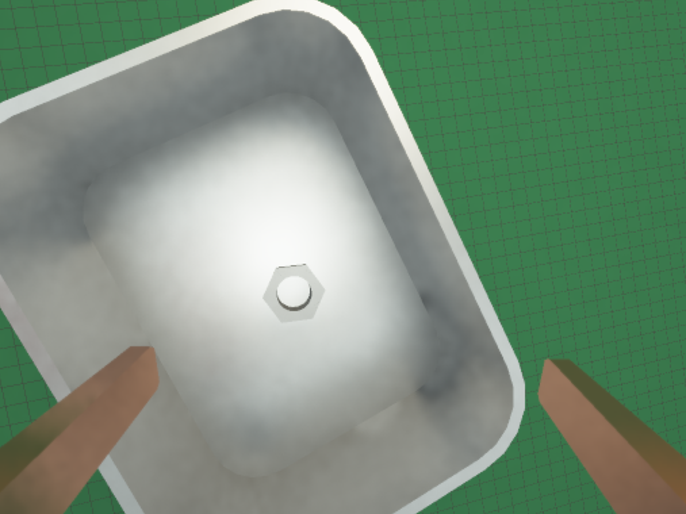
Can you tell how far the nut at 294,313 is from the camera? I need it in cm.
21.7 cm
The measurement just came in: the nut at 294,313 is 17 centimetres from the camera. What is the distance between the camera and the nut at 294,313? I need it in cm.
17 cm
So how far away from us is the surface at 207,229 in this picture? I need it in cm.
17.6 cm
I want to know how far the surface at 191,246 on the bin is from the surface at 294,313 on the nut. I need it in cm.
5.8 cm
